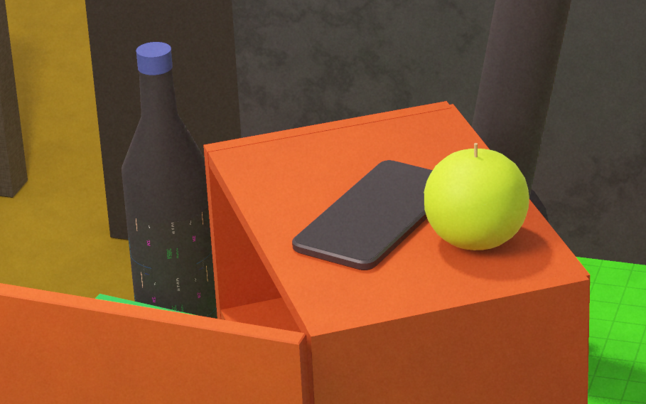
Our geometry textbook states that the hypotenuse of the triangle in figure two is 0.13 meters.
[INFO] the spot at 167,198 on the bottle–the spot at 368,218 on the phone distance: 0.36 meters
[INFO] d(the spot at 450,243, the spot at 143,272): 0.48 meters
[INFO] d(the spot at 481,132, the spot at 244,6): 0.51 meters
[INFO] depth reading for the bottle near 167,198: 1.92 meters
